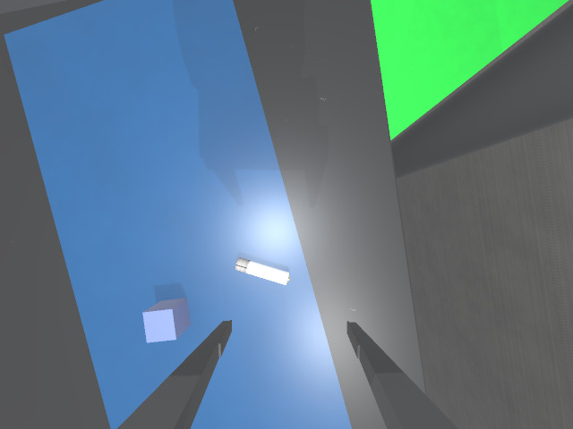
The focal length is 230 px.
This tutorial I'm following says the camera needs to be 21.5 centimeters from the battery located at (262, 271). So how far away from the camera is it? 18.8 centimeters.
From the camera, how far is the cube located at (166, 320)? 17.9 centimeters.
